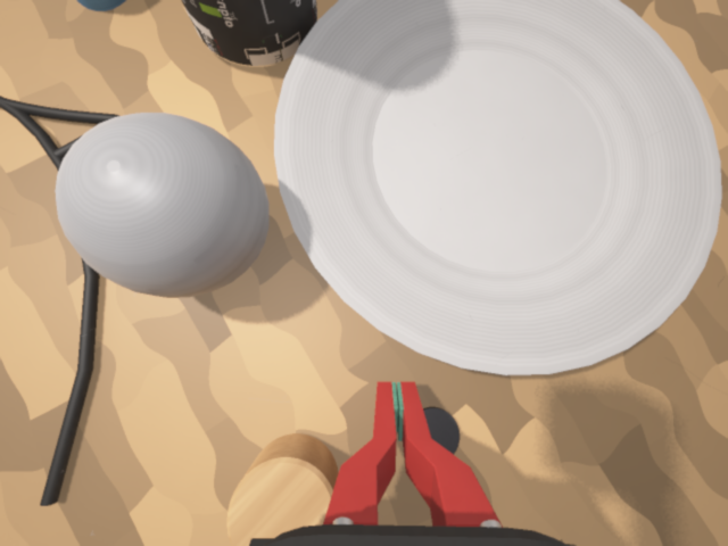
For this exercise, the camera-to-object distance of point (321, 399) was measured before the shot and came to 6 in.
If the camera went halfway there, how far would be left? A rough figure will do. 3 in
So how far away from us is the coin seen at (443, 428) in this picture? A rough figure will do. Approx. 6 in
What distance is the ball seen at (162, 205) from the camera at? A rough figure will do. Approx. 4 in
